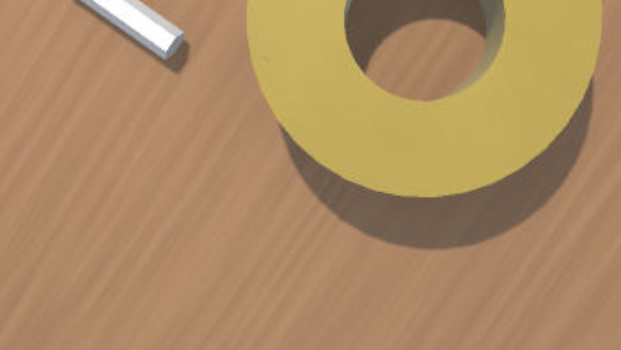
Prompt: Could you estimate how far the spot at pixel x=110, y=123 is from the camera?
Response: 16 cm

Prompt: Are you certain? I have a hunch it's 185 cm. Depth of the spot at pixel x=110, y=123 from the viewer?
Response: 16 cm

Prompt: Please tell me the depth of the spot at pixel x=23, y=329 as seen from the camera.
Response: 17 cm

